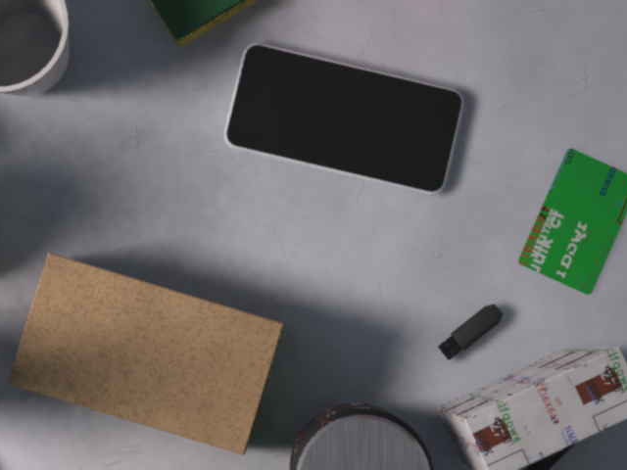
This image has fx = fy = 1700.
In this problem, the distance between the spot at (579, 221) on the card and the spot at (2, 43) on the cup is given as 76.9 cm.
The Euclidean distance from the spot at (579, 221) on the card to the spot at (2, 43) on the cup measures 76.9 cm.
